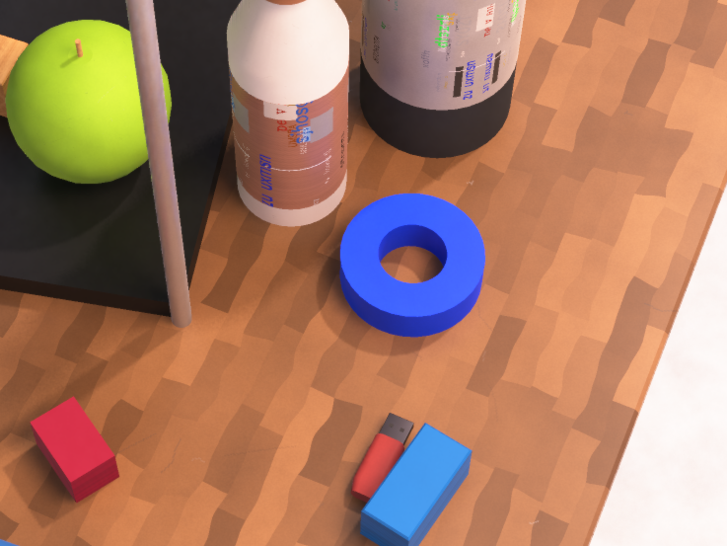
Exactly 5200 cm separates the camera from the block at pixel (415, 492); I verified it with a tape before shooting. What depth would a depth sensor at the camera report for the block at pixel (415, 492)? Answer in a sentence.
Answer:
That 5200 cm doesn't fit this picture. I'd estimate 77.1 cm.
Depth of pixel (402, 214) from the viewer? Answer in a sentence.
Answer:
I'd say 85.2 cm.
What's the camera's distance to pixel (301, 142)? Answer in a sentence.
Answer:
I'd estimate 81.1 cm.
